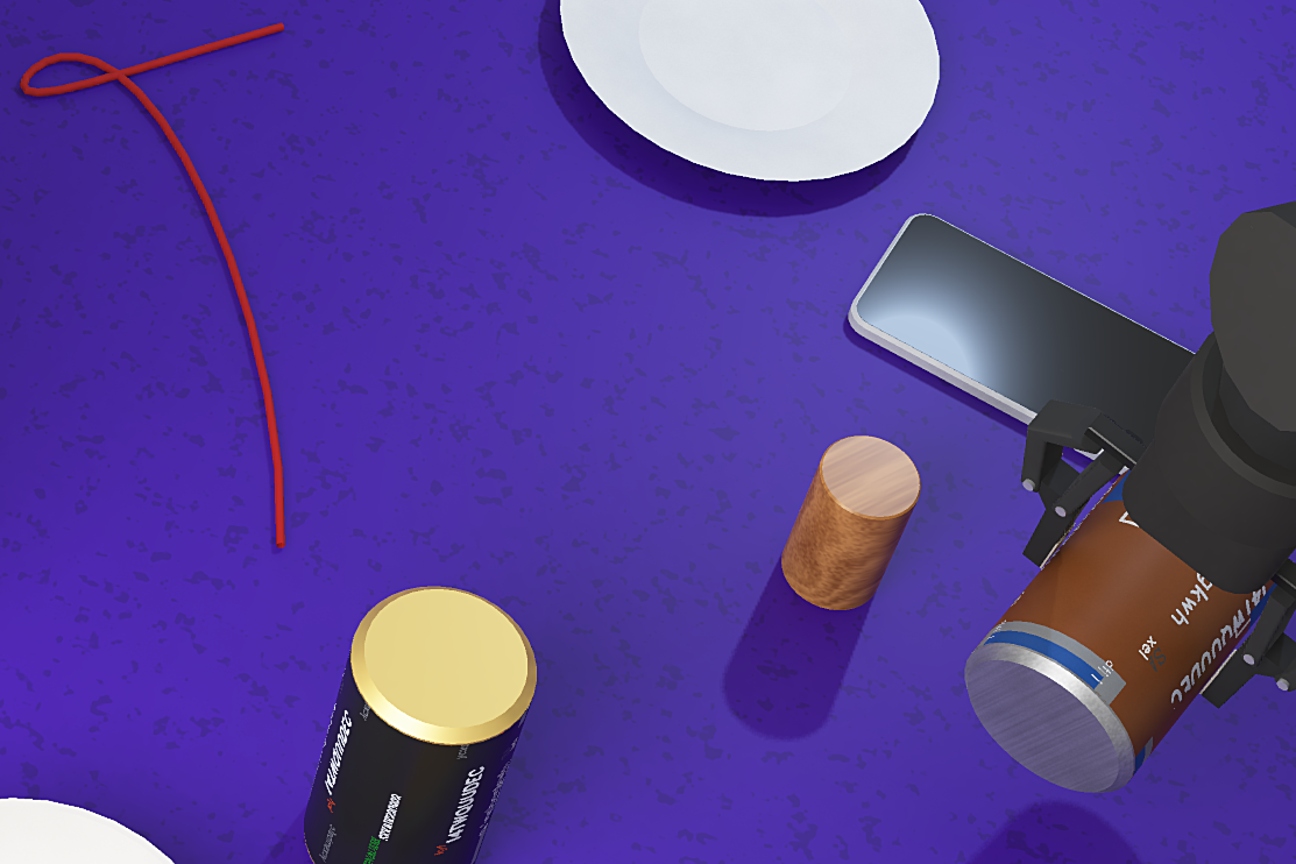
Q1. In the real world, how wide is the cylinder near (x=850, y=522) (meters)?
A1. 0.04 m

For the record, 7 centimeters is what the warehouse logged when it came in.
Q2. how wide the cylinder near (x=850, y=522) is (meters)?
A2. 0.07 m

